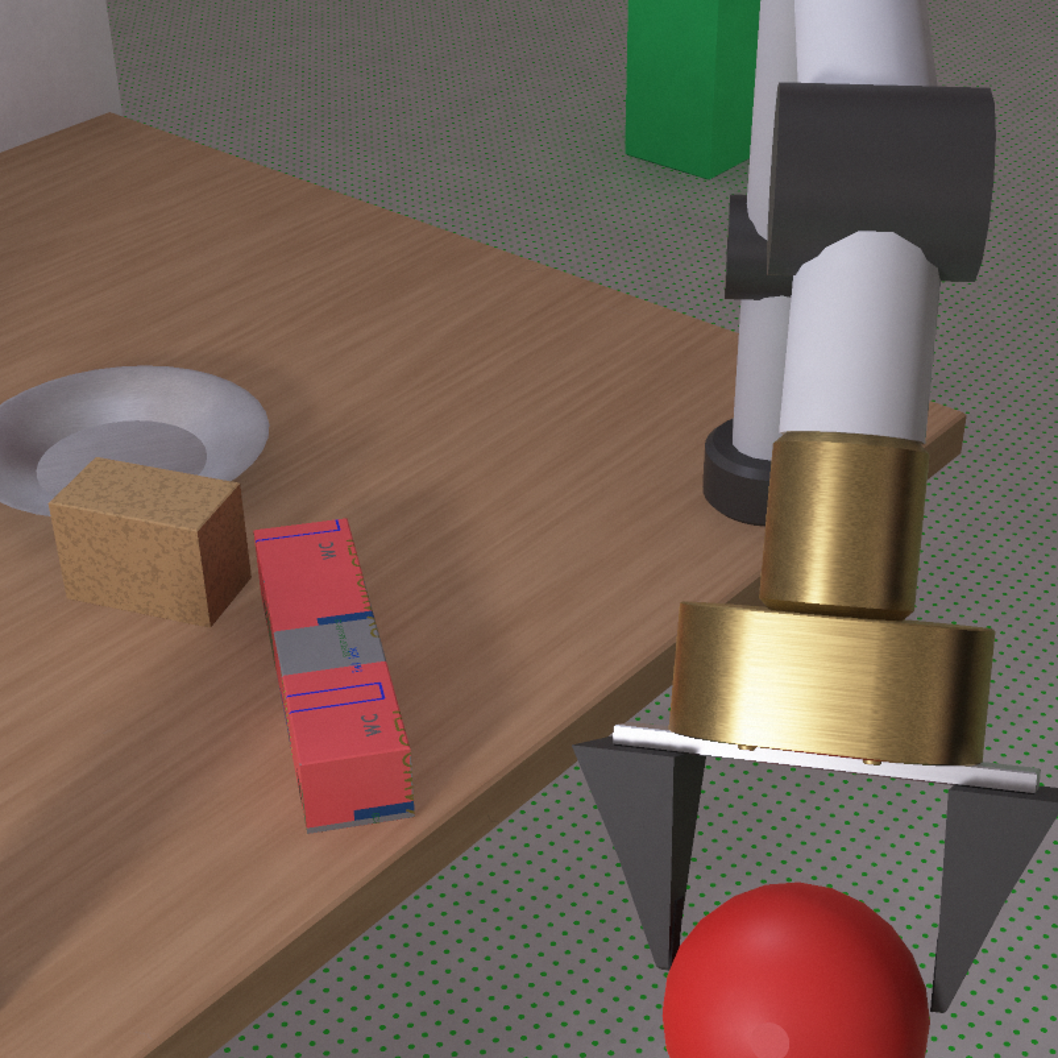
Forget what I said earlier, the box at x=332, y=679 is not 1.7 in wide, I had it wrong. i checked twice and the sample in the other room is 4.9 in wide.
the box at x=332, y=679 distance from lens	32.6 in
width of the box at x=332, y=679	1.9 in
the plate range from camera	42.5 in
